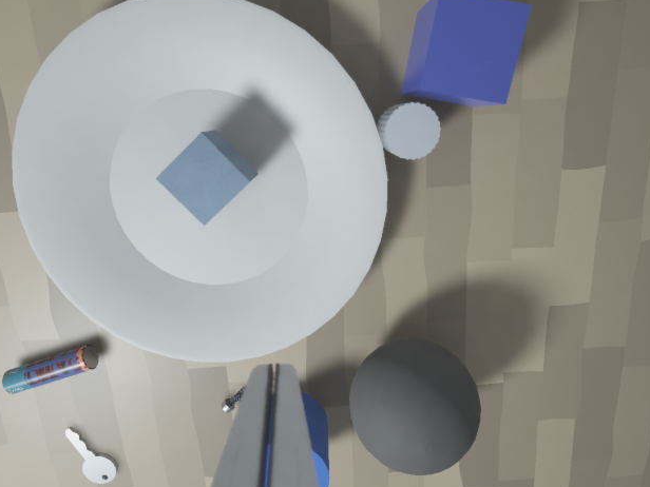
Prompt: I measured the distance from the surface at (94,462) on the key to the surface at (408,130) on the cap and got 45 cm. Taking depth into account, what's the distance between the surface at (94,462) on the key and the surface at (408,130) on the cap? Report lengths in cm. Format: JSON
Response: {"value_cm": 45}

